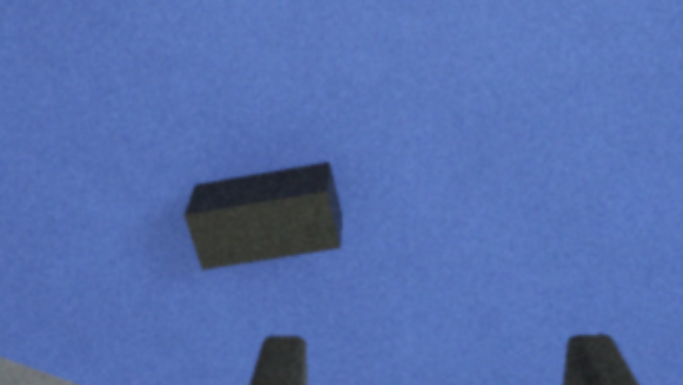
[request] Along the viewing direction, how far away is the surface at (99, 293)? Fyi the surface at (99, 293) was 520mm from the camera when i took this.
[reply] 520mm.
